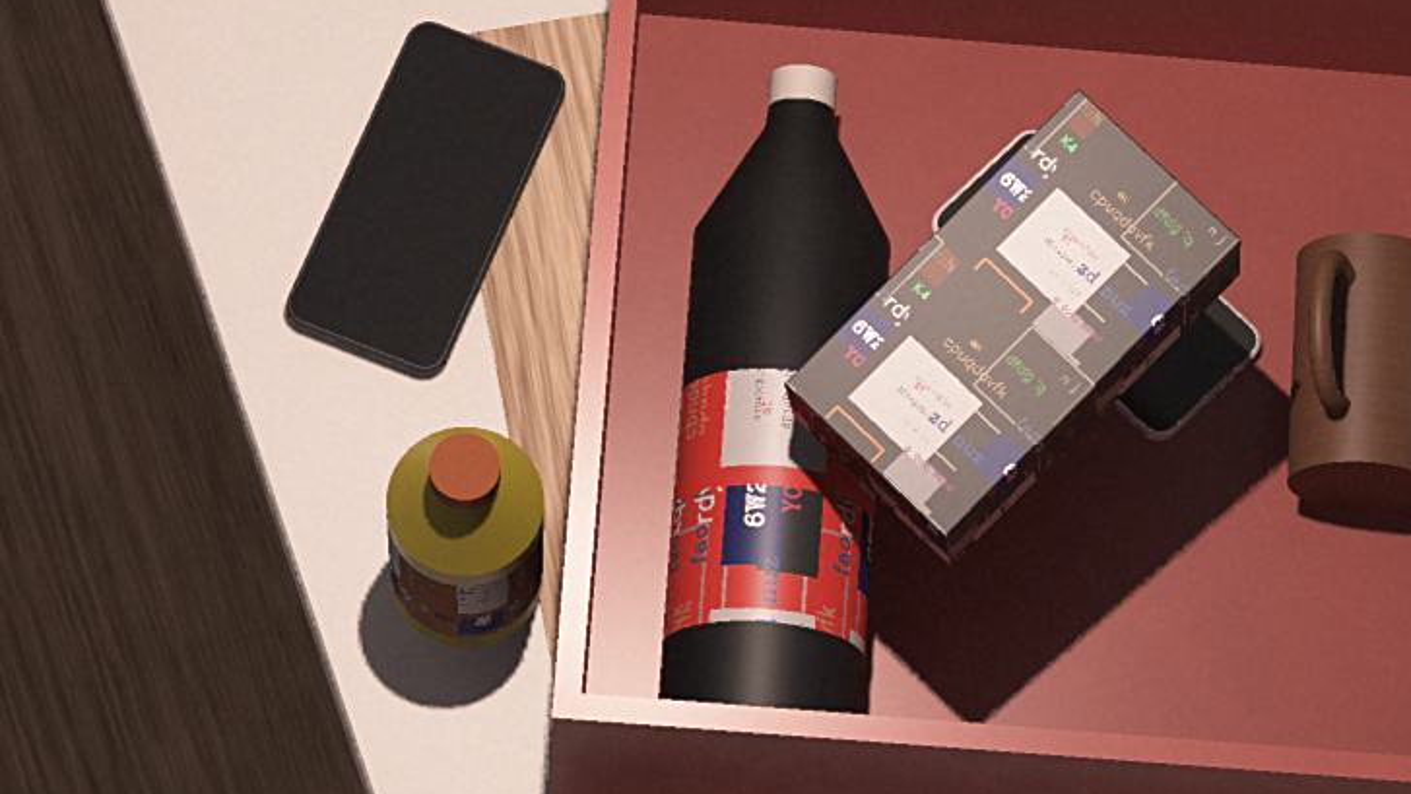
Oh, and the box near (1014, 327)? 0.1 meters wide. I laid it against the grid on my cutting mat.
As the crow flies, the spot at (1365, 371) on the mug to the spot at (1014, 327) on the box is 0.2 meters.
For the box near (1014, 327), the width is 0.1 meters.
